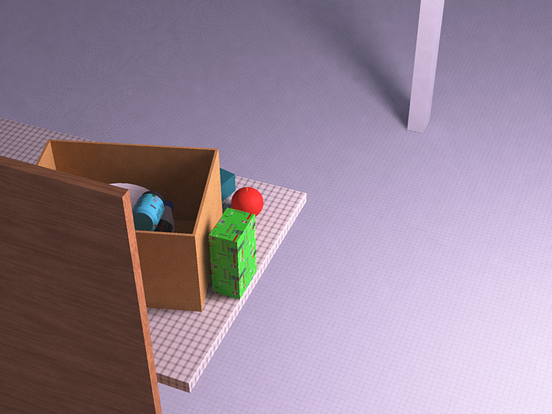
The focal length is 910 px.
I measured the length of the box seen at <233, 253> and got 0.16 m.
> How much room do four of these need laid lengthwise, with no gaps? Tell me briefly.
That comes to 0.64 m.
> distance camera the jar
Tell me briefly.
1.56 m.
